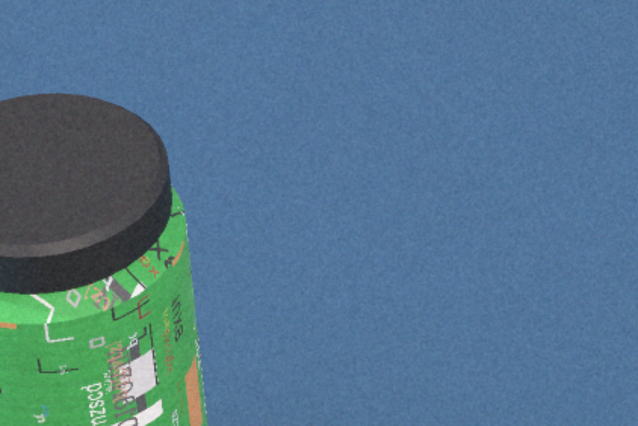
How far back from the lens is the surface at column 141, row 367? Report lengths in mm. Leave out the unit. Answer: 694
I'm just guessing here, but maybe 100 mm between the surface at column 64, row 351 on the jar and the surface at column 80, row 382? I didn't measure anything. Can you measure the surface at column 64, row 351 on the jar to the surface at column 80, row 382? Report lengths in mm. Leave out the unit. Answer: 11
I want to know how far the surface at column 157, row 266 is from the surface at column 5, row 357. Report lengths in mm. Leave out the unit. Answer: 41
